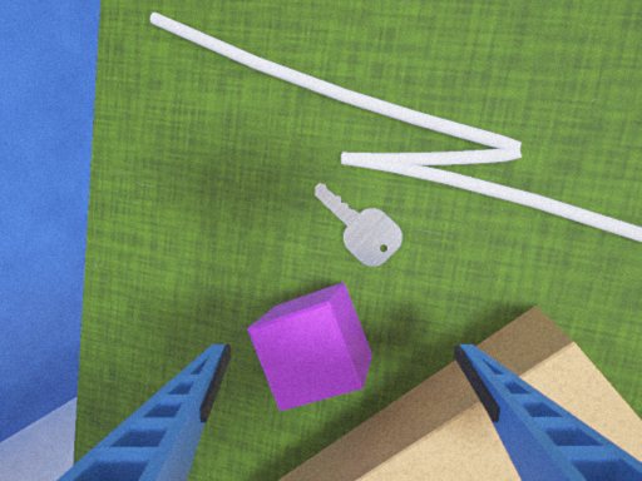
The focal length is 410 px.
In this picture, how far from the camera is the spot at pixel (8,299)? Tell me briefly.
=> The spot at pixel (8,299) is at a depth of 0.438 metres.
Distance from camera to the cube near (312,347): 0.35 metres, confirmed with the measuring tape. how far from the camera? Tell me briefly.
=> In camera coordinates, the cube near (312,347) has a depth of 0.35 metres.
